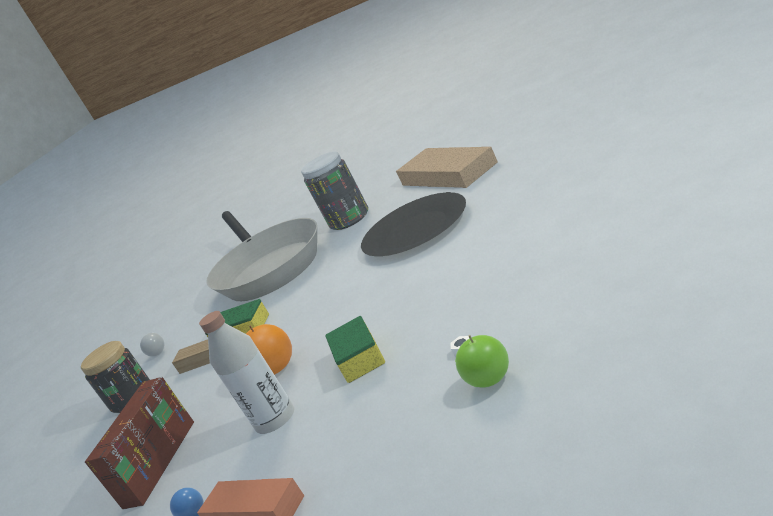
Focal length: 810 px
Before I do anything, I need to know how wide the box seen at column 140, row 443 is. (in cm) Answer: 9.6 cm.
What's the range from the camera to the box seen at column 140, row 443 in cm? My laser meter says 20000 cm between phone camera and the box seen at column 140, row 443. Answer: 20000 cm can't be right. It looks like about 108.1 cm.
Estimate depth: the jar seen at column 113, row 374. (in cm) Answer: 129.4 cm.
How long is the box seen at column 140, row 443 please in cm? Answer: 16.2 cm.
